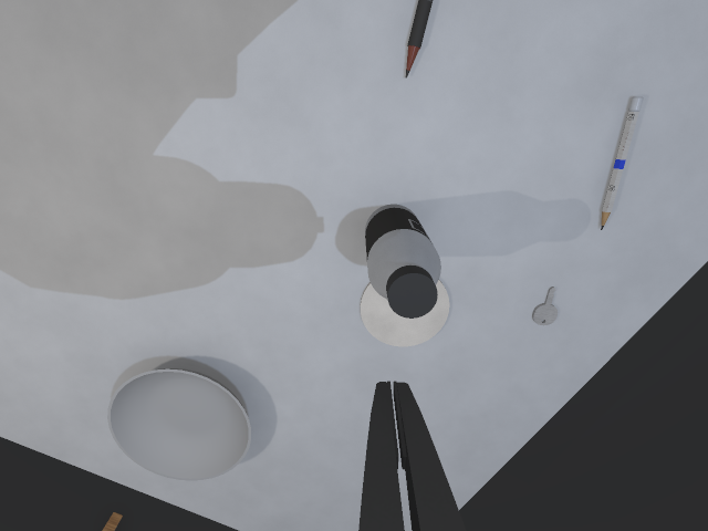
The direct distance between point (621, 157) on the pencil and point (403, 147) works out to 19 cm.
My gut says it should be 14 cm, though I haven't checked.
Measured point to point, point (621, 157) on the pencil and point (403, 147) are 19 cm apart.
